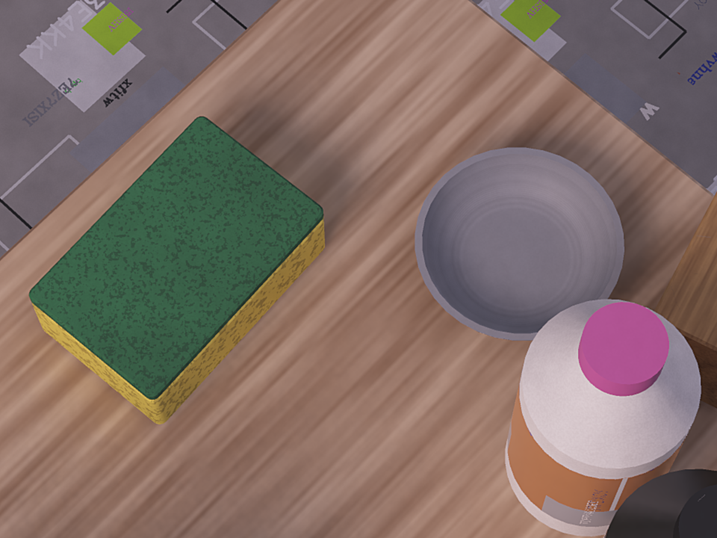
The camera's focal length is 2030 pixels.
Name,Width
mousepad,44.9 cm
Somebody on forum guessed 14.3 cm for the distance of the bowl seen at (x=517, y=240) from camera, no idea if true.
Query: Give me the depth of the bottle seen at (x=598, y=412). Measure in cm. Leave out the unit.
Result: 71.2
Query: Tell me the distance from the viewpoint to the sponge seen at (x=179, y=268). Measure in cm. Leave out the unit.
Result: 81.5
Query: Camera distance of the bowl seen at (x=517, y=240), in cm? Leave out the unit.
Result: 85.7
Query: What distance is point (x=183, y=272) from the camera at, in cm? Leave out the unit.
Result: 81.4
